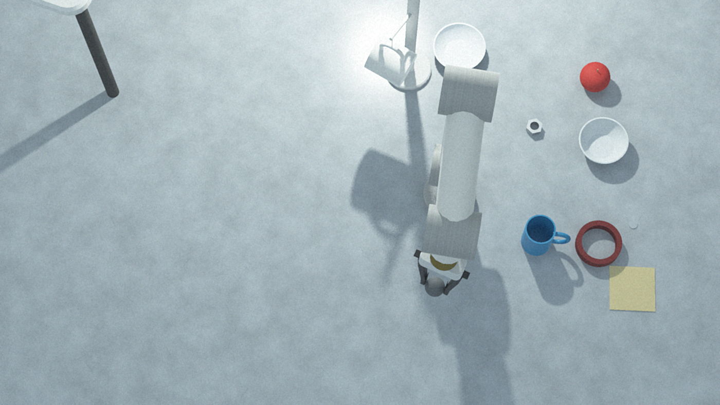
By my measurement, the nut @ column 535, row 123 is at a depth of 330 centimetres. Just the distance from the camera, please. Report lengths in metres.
3.3 m
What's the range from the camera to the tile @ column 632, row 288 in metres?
3.19 m
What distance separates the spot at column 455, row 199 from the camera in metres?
2.59 m
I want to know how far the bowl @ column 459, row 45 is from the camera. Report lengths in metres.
3.37 m
